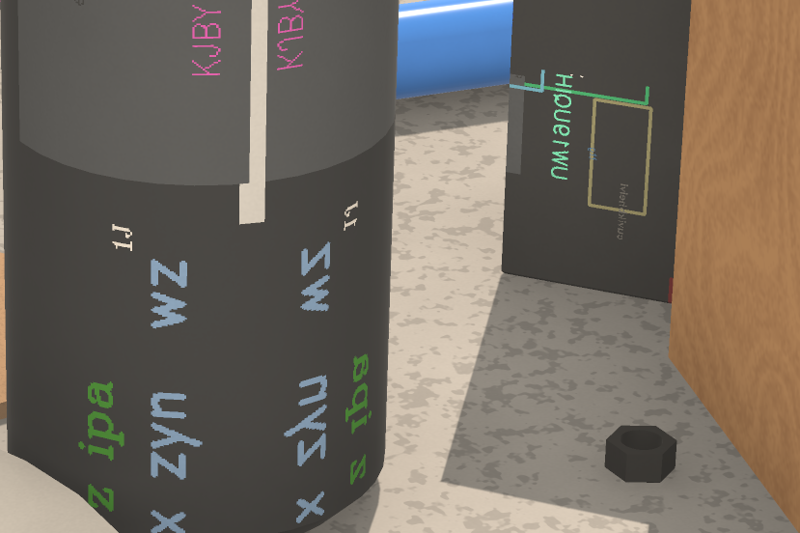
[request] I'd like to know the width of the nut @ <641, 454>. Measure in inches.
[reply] 0.6 in
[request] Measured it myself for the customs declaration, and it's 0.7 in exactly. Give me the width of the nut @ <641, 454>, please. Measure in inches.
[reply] 0.7 in
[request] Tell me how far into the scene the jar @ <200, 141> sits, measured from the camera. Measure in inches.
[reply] 32.8 in
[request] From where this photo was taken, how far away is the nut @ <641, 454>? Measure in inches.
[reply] 35.9 in
